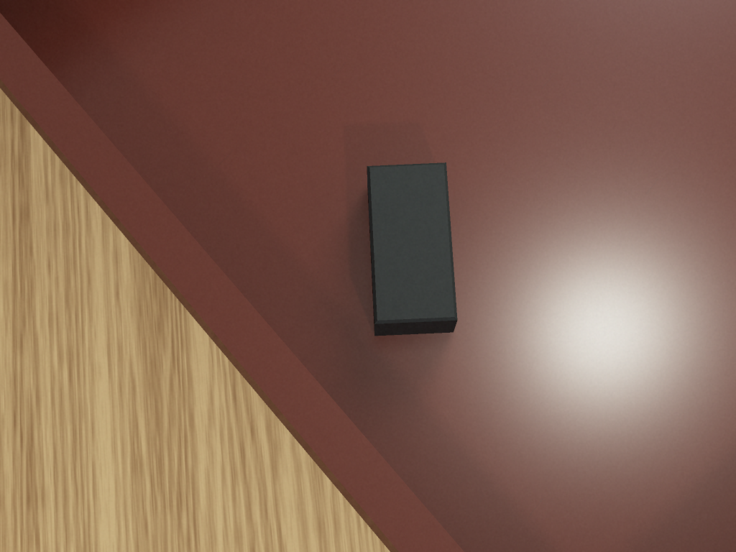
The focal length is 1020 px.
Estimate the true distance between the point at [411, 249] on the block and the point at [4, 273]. Around 14.7 cm.
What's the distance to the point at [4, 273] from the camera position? 36.8 cm, roughly.
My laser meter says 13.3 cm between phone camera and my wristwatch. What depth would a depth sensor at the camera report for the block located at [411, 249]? About 34.5 cm from the camera.
